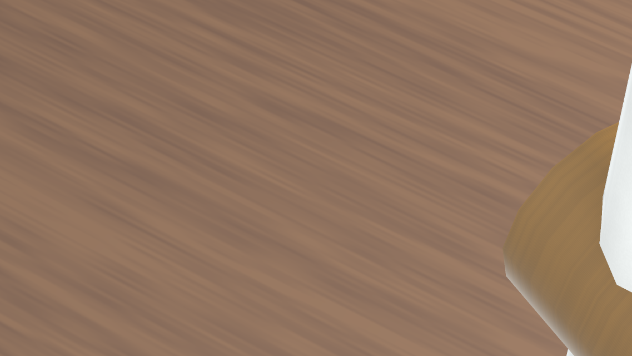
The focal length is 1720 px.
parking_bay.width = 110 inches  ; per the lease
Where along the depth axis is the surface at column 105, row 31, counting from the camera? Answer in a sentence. Along the camera's viewing axis, the surface at column 105, row 31 is 32 inches out.
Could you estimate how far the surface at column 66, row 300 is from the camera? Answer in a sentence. Seen from the camera, the surface at column 66, row 300 lies at a depth of 28 inches.
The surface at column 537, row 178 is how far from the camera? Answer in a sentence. Seen from the camera, the surface at column 537, row 178 lies at a depth of 30 inches.
